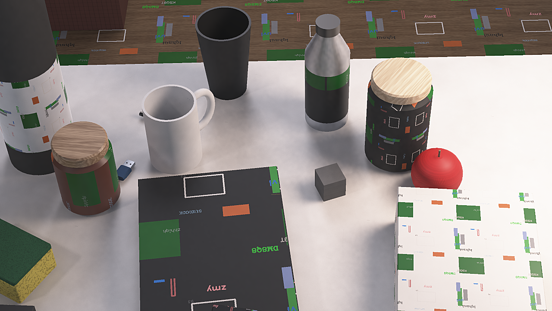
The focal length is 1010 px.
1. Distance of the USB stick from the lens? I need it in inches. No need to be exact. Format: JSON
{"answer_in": 50}
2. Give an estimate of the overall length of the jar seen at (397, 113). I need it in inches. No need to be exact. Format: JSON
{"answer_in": 6}
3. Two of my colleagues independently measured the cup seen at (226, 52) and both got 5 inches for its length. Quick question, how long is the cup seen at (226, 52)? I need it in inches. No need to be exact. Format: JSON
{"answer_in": 5}
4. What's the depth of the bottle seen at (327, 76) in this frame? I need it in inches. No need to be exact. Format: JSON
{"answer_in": 51}
